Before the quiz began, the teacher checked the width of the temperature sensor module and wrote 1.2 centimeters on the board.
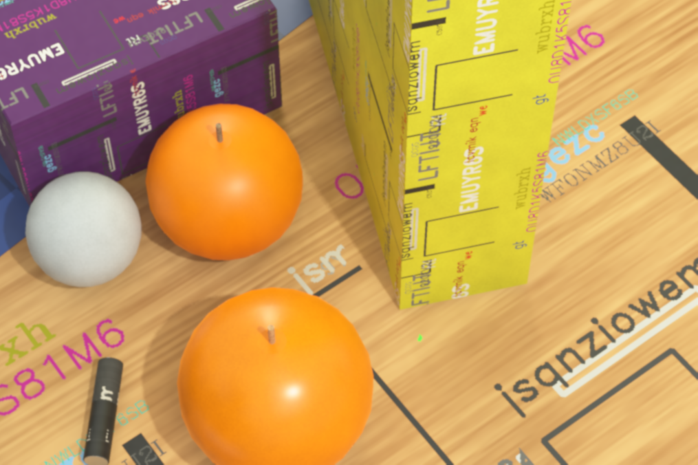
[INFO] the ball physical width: 4.7 centimeters.
